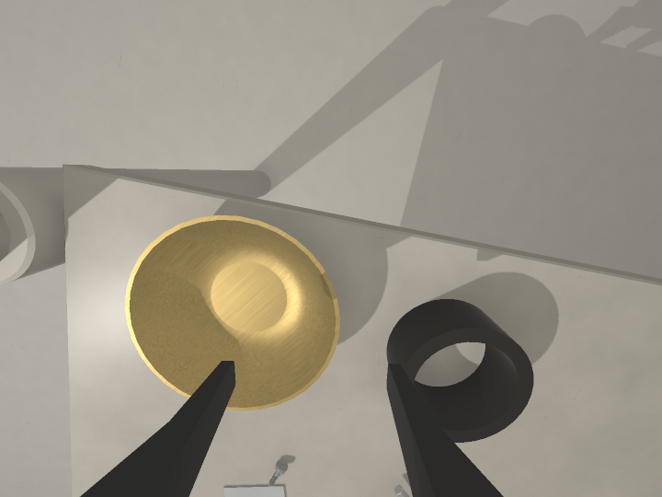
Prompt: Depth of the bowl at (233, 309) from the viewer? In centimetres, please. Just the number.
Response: 25

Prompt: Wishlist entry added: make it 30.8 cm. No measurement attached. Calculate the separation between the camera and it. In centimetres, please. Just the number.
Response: 25

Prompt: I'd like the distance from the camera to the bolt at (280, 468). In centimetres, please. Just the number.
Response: 28.5

